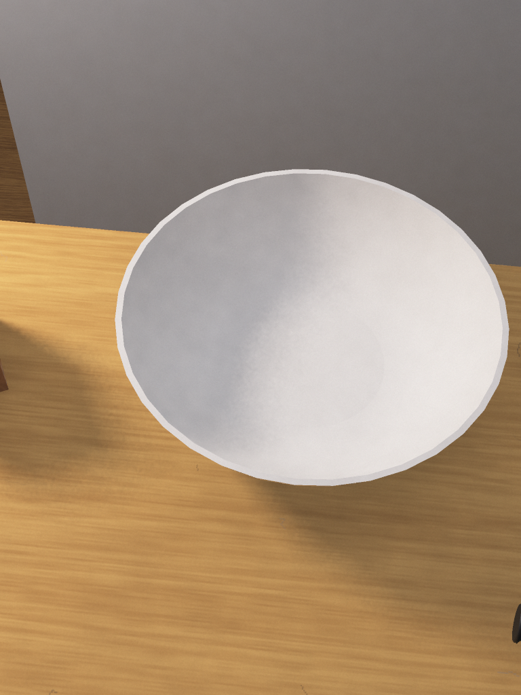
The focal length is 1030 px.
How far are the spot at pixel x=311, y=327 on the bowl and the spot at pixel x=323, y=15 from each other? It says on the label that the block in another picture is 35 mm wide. 428 mm
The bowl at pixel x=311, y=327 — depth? 533 mm
